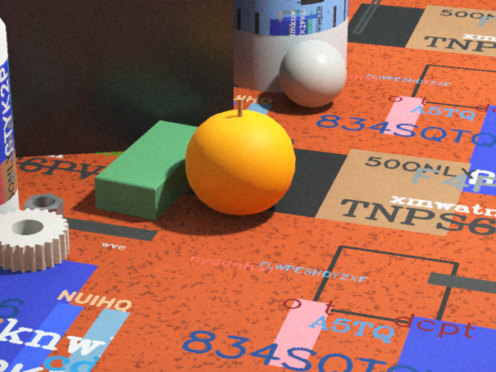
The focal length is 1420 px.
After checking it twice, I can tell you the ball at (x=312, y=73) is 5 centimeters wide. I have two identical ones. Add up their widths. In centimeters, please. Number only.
10
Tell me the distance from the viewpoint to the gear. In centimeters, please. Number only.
87.9
